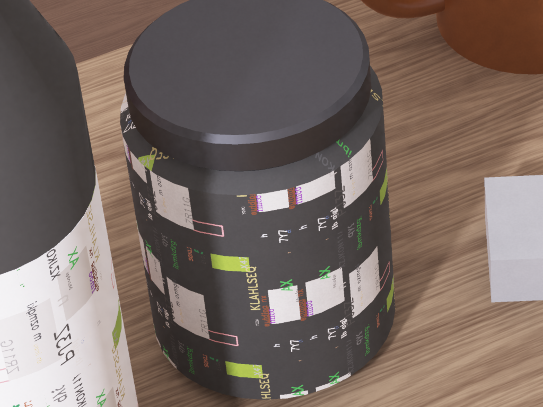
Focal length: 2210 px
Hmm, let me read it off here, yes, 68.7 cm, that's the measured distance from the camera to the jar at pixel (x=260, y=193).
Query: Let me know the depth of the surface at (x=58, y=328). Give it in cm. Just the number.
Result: 62.1
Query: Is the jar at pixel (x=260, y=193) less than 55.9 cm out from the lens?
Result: no
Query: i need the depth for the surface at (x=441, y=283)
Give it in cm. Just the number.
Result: 79.4
